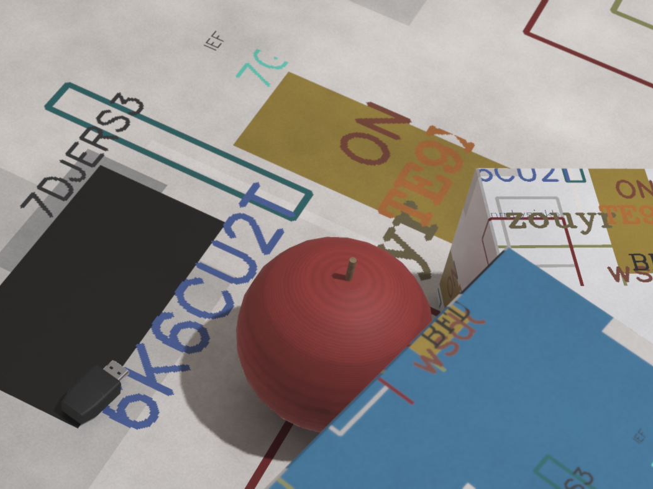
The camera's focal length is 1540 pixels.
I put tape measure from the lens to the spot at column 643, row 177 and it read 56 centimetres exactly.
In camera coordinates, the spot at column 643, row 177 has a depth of 56 centimetres.
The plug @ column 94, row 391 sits 54.8 centimetres from the camera.
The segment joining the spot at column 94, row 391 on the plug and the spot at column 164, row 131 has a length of 14 centimetres.
